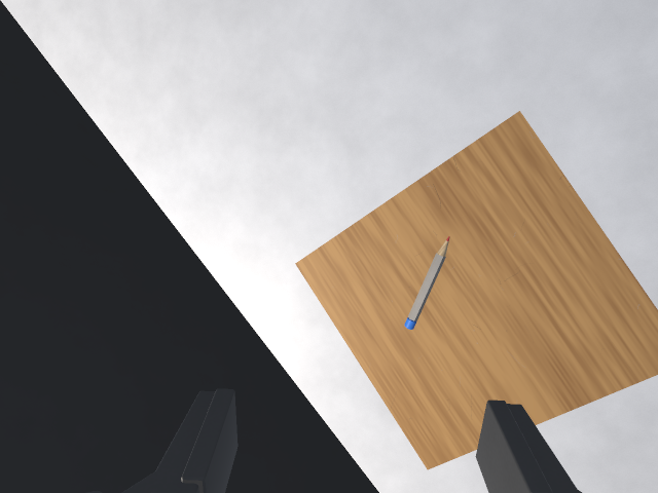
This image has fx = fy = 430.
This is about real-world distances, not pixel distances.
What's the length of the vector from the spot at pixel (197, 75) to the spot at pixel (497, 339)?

Taking depth into account, the spot at pixel (197, 75) and the spot at pixel (497, 339) are 0.418 meters apart.

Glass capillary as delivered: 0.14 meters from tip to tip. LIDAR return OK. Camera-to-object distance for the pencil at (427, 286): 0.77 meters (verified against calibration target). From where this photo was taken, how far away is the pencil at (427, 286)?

The pencil at (427, 286) is at a depth of 0.77 meters.

